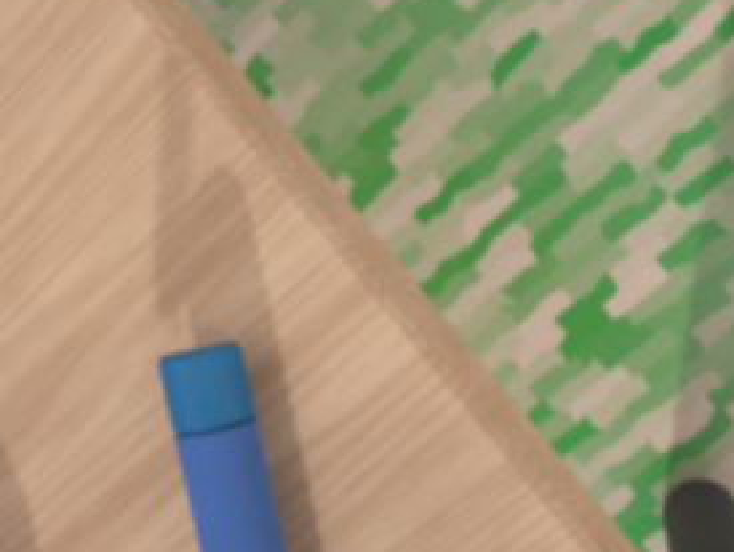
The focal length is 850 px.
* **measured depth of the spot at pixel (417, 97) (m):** 1.047
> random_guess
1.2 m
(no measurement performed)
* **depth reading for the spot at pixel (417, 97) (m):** 1.047
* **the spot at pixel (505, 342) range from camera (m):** 1.027
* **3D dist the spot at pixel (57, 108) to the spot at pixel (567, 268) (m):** 0.885
